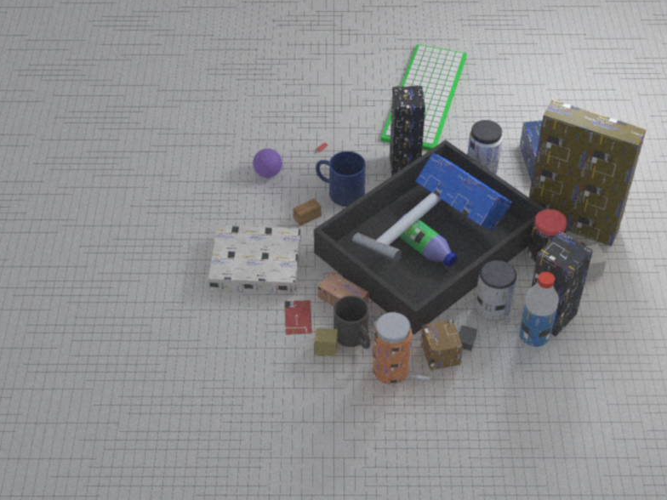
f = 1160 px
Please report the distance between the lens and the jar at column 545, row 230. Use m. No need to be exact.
2.4m from the camera.
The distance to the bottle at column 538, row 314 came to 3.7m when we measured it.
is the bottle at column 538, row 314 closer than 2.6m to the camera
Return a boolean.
False
